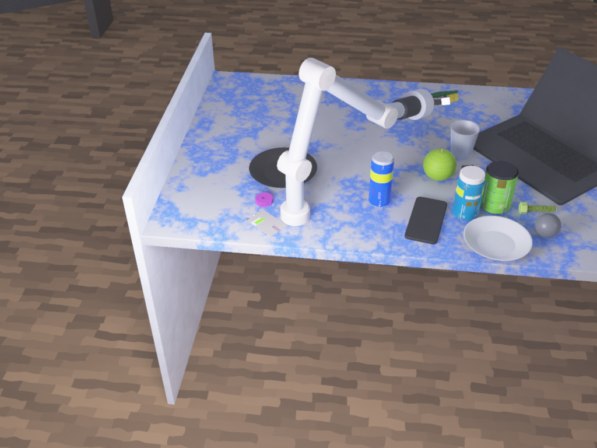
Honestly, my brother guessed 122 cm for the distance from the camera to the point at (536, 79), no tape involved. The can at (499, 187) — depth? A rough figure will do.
About 163 cm from the camera.
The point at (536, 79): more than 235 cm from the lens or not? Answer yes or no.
yes
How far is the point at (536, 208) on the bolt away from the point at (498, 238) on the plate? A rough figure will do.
Straight line: 14 cm.
